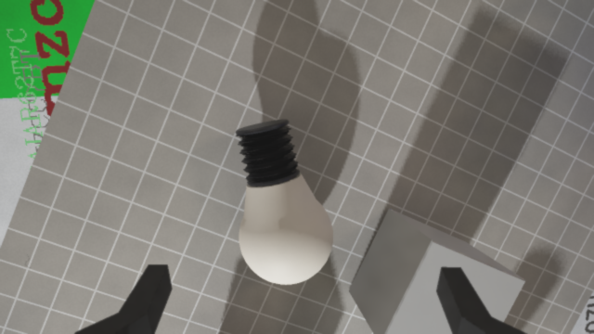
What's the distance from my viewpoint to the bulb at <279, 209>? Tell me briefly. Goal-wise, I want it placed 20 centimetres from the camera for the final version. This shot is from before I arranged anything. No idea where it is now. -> The depth is 18.1 centimetres.
